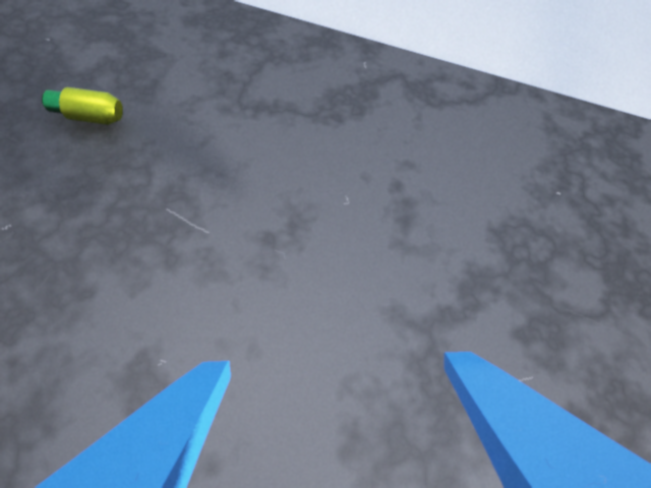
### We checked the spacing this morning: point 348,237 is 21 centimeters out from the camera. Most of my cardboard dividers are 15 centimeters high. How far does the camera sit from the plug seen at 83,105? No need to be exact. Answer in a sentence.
The scene depth at the plug seen at 83,105 is 22 centimeters.

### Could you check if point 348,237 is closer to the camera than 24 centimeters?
Yes

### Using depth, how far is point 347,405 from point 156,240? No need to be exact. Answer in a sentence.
Between point 347,405 and point 156,240, the distance is 11 centimeters.

